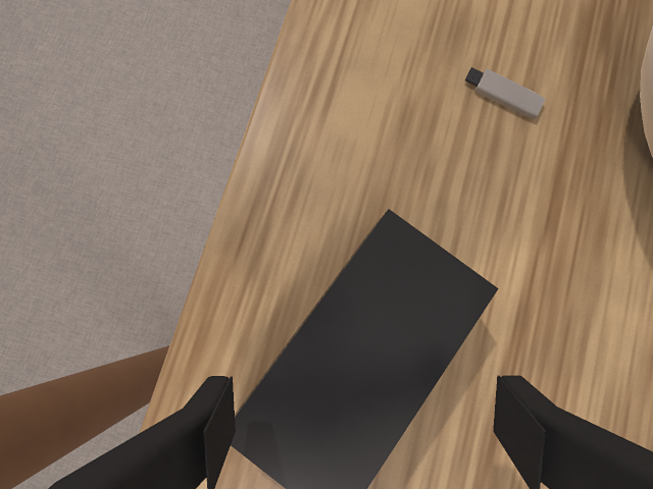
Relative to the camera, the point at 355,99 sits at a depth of 20 centimetres.
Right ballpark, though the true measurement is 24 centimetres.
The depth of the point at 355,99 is 24 centimetres.
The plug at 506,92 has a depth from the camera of 24 centimetres.
